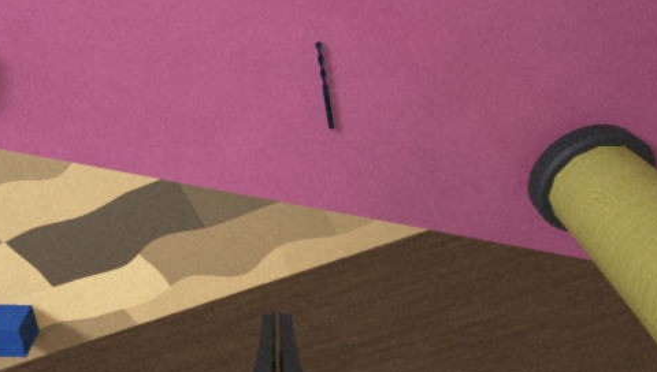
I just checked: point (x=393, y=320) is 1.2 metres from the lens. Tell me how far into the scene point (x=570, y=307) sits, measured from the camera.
About 1.224 metres
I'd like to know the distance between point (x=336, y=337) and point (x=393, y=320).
About 0.132 metres
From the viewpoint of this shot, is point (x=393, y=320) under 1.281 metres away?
Yes
